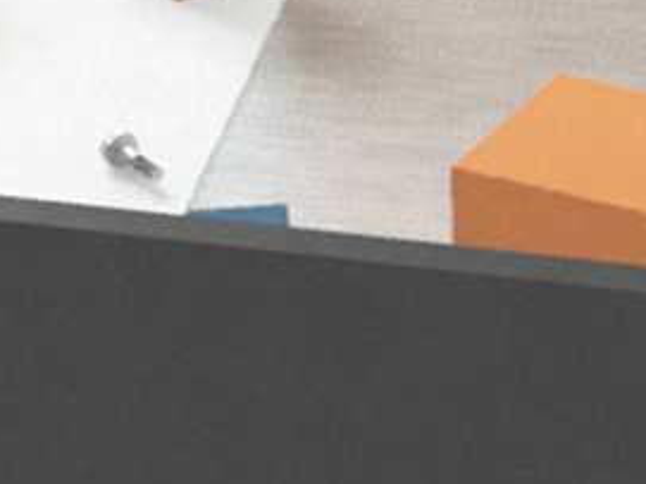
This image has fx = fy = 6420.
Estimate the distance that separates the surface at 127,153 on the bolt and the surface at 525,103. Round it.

about 0.2 metres

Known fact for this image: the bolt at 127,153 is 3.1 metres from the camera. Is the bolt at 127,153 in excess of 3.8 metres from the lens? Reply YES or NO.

NO

